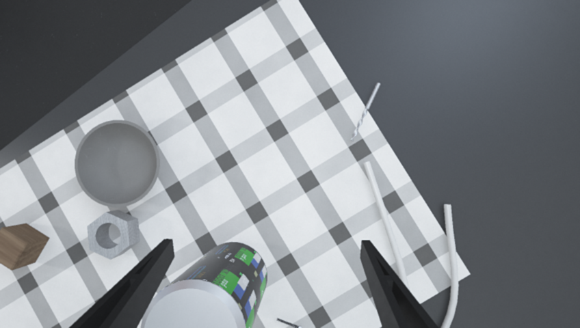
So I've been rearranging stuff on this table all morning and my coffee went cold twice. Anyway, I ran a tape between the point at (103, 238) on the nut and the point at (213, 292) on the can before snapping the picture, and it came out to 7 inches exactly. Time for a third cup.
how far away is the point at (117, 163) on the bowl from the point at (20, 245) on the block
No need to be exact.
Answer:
Straight line: 4 inches.
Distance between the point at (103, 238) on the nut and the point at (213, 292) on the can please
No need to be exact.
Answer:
That's given as 7 inches.
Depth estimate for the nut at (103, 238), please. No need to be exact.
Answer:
The camera is 12 inches from the nut at (103, 238).
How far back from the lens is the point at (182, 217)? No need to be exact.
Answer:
13 inches.
